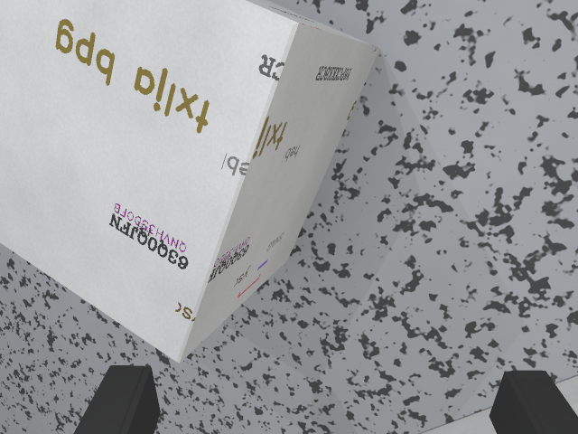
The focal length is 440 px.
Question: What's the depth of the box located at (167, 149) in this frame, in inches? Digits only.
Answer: 4.5

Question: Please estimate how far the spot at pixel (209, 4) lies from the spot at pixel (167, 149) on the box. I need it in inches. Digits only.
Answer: 1.5

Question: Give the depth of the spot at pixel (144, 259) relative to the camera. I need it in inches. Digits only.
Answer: 5.1

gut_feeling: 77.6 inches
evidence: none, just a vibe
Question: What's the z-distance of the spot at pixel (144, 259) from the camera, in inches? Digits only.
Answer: 5.1

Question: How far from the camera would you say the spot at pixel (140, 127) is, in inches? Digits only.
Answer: 4.6

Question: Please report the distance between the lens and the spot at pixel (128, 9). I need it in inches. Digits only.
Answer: 4.2

